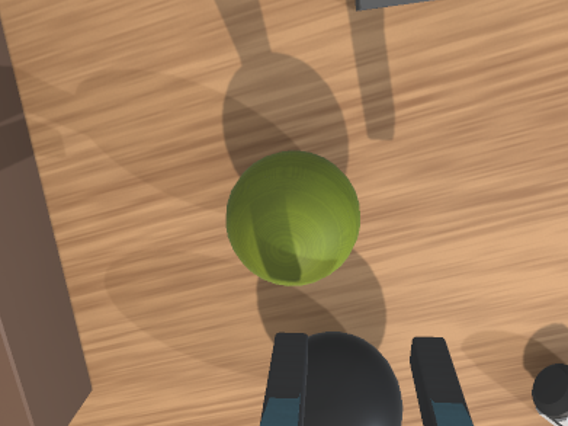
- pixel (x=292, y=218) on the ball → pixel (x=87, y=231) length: 9.8 cm
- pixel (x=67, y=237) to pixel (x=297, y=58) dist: 11.4 cm
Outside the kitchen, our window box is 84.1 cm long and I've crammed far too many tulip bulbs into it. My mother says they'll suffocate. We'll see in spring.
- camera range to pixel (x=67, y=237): 18.5 cm
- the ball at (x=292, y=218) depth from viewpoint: 12.3 cm
